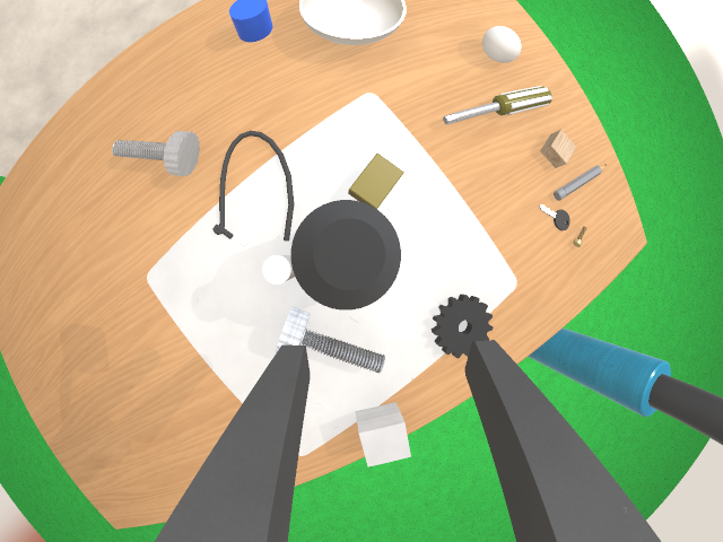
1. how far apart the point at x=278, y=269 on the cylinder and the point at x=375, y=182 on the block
around 101 mm
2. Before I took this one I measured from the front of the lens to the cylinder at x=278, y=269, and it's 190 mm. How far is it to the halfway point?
95 mm
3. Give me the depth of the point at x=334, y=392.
around 252 mm
